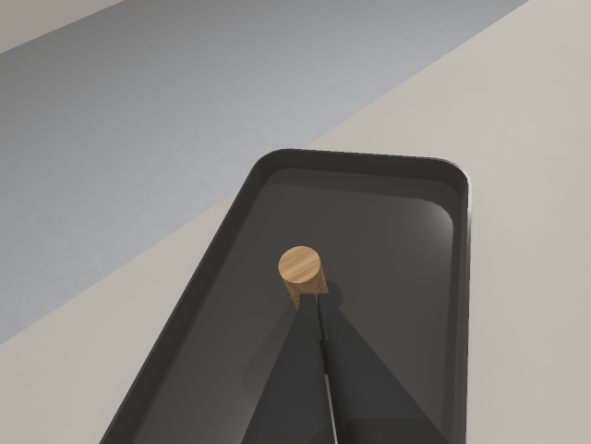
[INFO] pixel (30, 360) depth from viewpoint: 0.245 m
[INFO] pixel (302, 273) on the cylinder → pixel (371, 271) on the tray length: 0.07 m
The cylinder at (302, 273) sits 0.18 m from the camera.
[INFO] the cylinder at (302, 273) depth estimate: 0.18 m
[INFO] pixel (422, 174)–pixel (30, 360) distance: 0.332 m
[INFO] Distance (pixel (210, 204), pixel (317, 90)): 0.833 m
